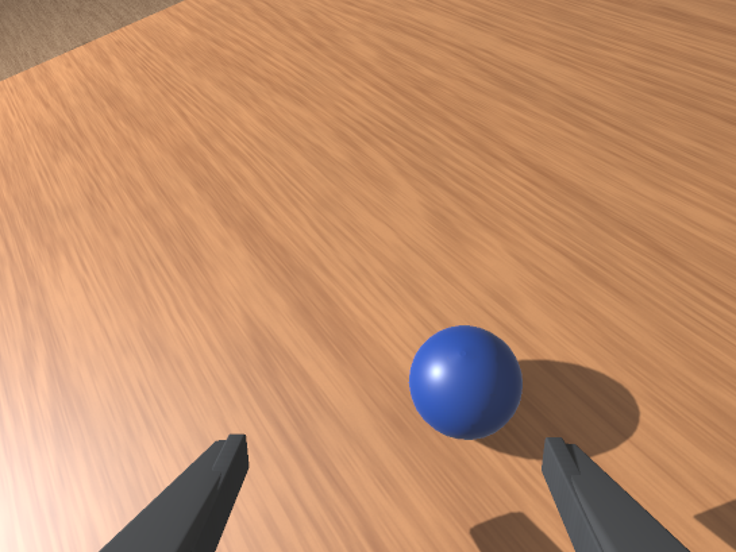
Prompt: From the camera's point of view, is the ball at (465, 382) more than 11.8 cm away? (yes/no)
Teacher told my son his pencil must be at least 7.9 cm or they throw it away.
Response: Yes.

